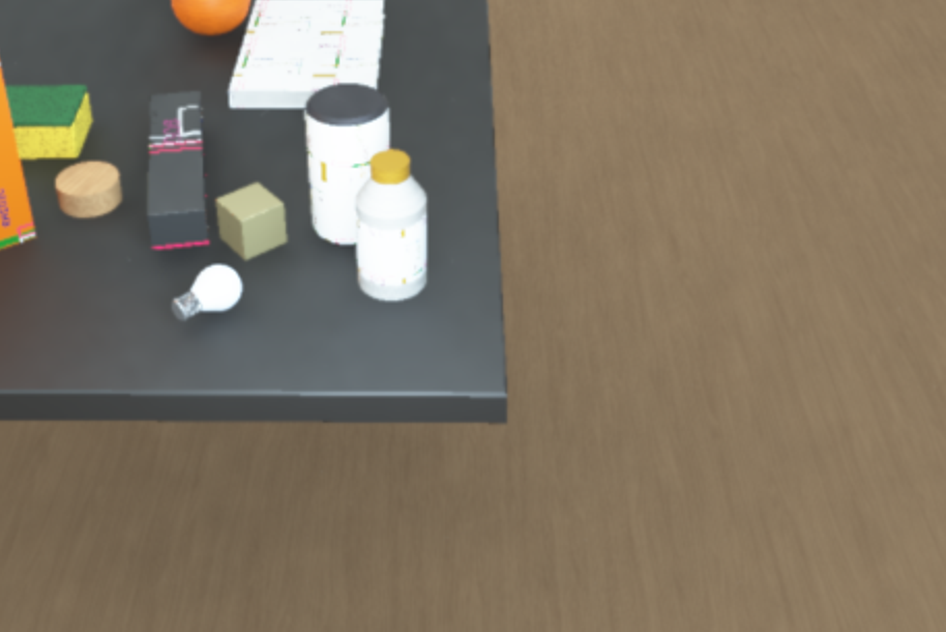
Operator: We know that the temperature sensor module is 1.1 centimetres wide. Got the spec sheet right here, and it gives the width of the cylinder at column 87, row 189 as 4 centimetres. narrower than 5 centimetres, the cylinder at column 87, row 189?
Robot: yes
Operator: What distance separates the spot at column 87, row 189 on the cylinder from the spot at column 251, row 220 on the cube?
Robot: It comes to 13 centimetres.
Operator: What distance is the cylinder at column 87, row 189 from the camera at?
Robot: The depth is 85 centimetres.
